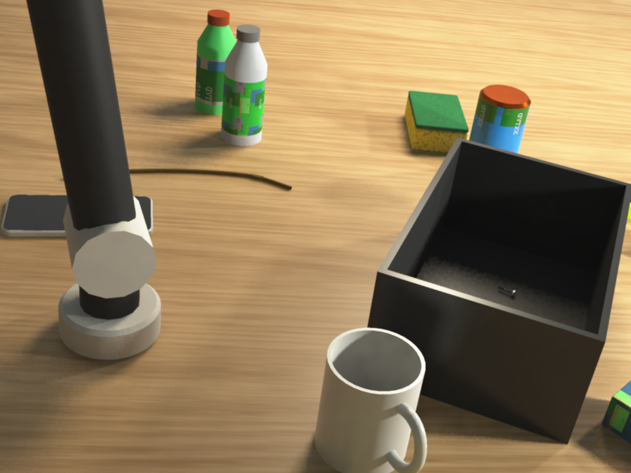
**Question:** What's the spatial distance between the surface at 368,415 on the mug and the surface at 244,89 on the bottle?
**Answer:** 57.6 cm

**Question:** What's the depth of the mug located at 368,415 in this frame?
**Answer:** 71 cm

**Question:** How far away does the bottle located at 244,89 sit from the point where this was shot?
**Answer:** 116.3 cm

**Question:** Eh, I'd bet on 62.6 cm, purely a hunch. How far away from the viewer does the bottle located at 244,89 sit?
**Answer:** 116.3 cm

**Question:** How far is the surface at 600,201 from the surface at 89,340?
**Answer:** 56.5 cm

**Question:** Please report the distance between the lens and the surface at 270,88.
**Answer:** 137 cm

